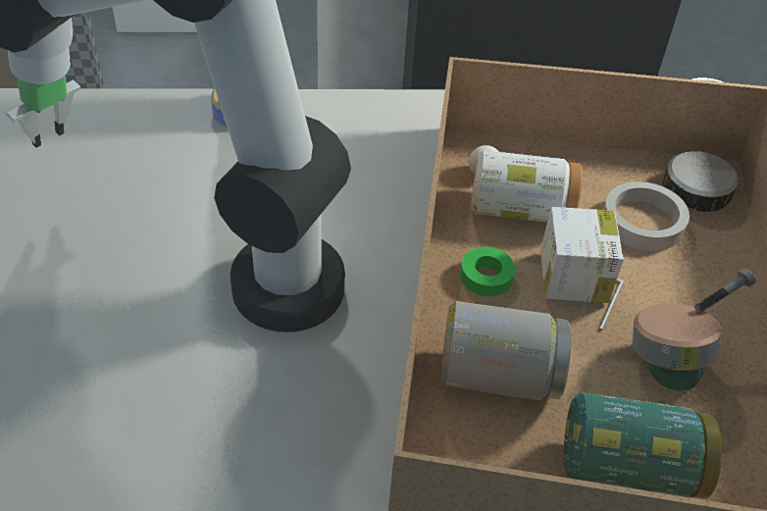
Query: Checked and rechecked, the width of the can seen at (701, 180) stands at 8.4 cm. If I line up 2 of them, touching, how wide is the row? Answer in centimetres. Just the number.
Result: 16.8
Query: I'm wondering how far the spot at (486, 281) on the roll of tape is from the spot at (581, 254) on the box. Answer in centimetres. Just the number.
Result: 11.1
